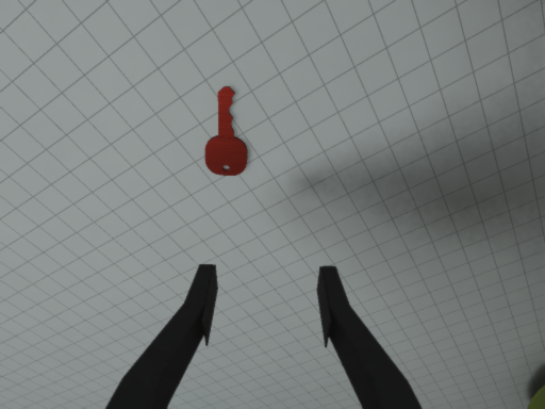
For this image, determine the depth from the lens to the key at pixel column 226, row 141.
~18.9 cm
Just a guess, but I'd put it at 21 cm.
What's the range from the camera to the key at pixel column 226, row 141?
~18.9 cm
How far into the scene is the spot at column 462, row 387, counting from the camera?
~34.7 cm
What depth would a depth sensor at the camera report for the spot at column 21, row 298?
~26.5 cm
